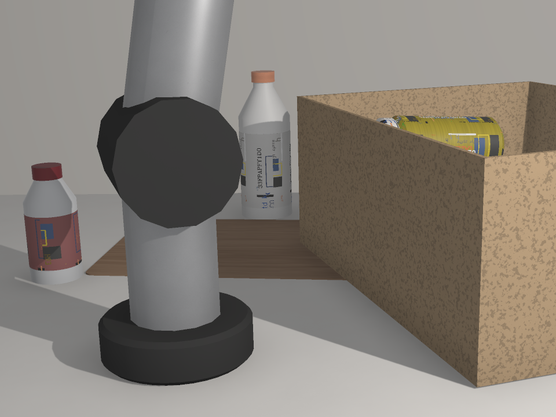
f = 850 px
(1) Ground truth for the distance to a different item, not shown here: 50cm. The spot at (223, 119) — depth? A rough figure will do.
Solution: The distance from the camera to the spot at (223, 119) is 61cm.
